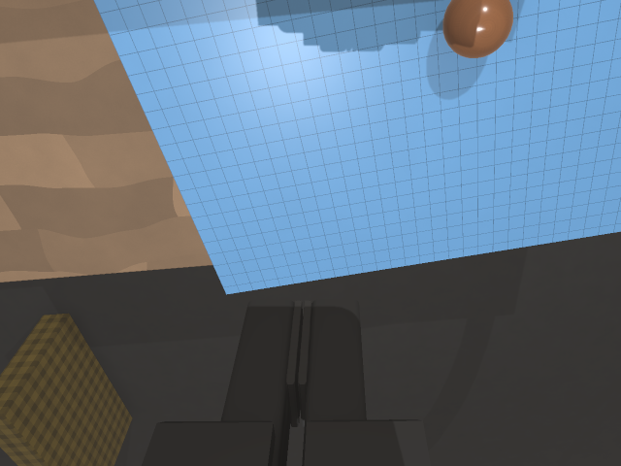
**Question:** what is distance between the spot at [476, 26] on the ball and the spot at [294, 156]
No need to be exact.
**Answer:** It's about 15 centimeters.

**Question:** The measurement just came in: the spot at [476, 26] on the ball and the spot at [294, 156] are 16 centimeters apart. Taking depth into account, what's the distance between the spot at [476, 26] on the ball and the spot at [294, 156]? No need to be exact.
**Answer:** 16 centimeters

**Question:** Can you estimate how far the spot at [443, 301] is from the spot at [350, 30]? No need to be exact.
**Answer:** 134 centimeters

